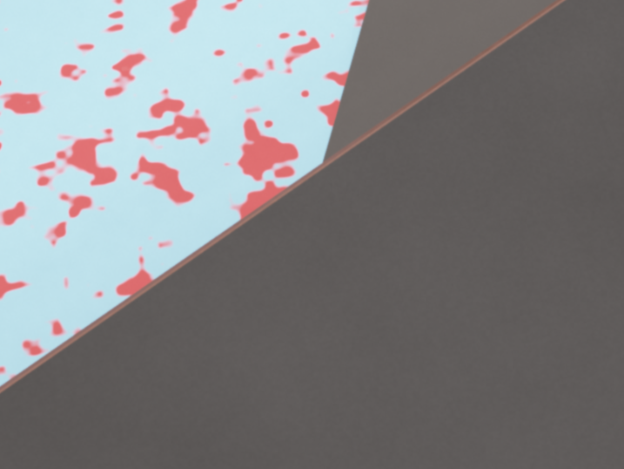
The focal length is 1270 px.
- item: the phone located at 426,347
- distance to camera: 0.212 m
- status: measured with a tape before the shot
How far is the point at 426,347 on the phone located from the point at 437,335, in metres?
0.003 m.
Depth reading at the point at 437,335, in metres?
0.213 m.
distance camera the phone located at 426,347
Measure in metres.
0.212 m.
